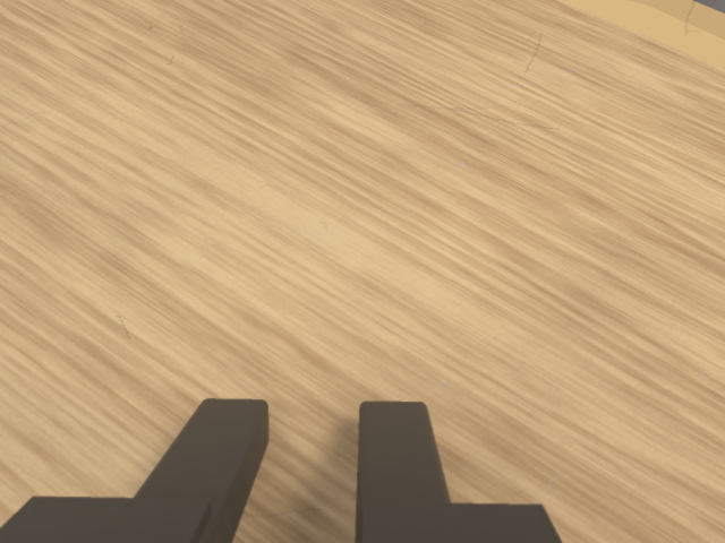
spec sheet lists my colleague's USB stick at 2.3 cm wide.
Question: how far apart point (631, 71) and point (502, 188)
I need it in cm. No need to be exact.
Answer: 7 cm

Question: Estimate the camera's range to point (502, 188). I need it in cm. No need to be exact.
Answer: 16 cm

